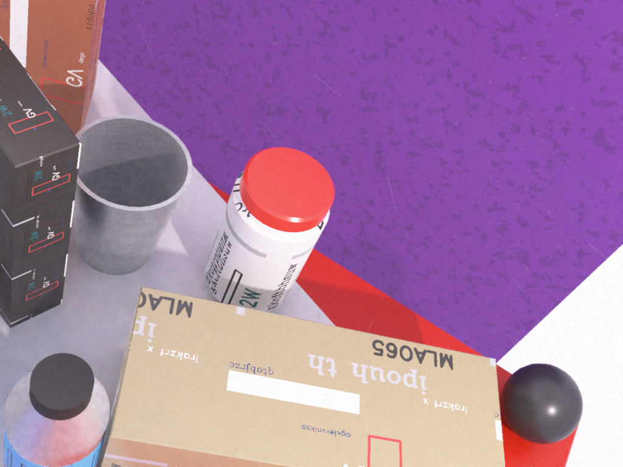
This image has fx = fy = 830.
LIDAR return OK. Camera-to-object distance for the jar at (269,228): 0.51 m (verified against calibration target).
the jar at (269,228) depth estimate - 0.51 m.
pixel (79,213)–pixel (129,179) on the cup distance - 0.061 m.
